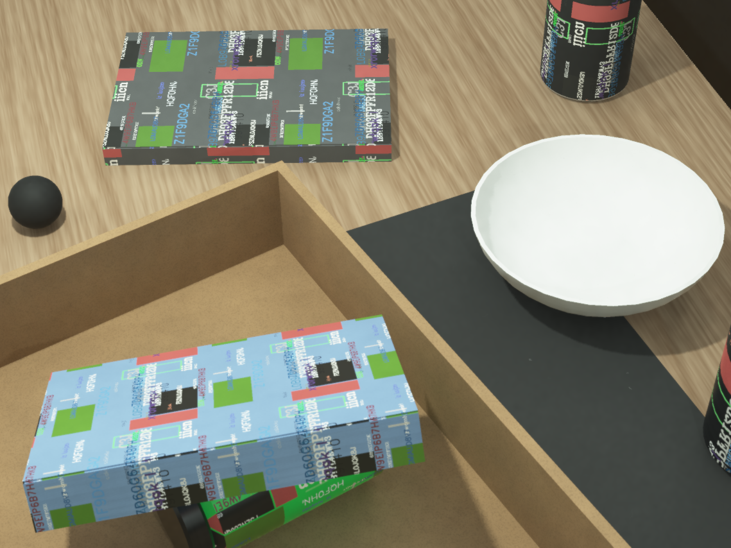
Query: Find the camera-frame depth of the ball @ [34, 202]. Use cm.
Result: 95.1 cm
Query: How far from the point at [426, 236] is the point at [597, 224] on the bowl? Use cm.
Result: 12.7 cm
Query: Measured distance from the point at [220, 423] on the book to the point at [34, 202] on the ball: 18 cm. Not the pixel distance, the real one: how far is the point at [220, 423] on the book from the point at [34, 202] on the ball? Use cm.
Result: 18 cm
